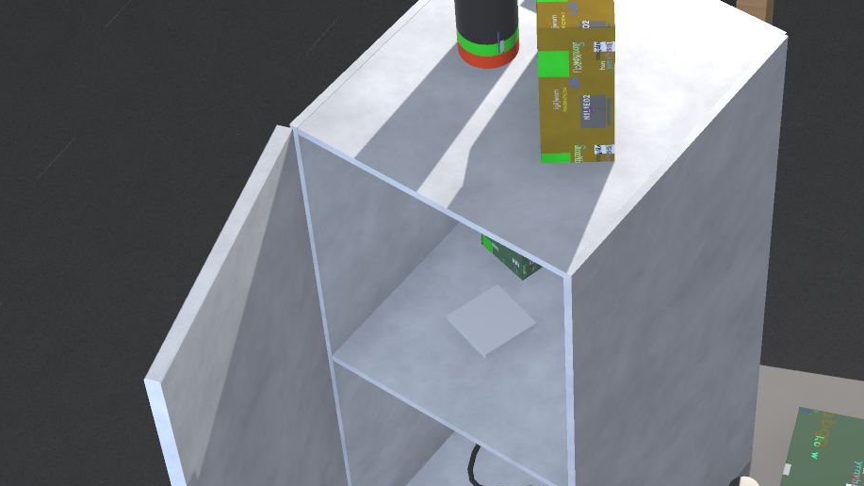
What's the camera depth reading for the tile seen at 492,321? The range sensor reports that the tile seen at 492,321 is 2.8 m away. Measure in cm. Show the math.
Distance = 280.0 cm (given)
No estimate is needed, so the answer is 280.0 cm.
